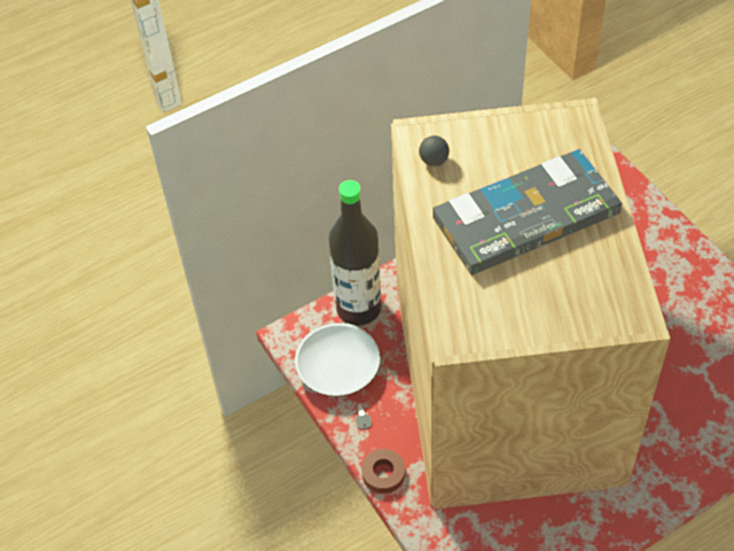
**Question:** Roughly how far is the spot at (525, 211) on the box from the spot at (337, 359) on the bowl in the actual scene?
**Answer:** roughly 1.6 ft

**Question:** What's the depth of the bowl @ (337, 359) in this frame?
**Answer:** roughly 6.5 ft

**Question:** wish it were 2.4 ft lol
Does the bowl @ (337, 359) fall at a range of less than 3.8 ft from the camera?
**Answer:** no

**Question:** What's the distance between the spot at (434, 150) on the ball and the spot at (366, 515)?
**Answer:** roughly 3.7 ft

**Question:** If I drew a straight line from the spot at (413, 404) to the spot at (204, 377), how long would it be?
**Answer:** roughly 3.1 ft

